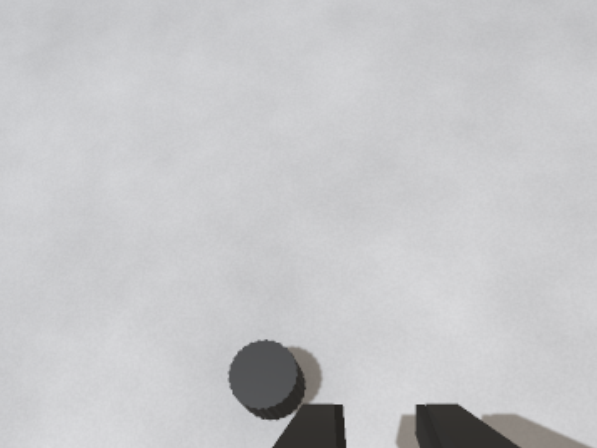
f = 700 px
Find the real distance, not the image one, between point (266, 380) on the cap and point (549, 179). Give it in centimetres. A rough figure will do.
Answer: 10 cm.
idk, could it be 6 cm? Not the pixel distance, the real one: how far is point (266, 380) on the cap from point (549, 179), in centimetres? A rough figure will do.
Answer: 10 cm.
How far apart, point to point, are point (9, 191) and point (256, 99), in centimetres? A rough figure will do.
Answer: 8 cm.
